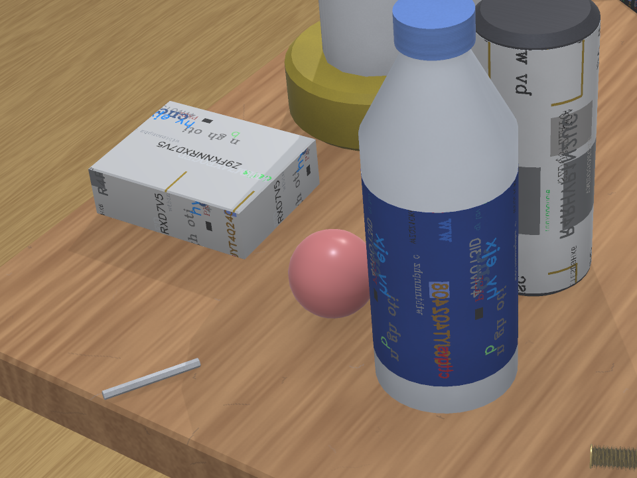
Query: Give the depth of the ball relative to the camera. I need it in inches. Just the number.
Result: 26
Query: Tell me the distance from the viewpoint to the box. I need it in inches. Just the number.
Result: 28.9
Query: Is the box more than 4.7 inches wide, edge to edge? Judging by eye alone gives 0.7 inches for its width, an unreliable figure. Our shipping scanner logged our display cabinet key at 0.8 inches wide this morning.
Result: no
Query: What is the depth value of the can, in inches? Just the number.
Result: 24.8
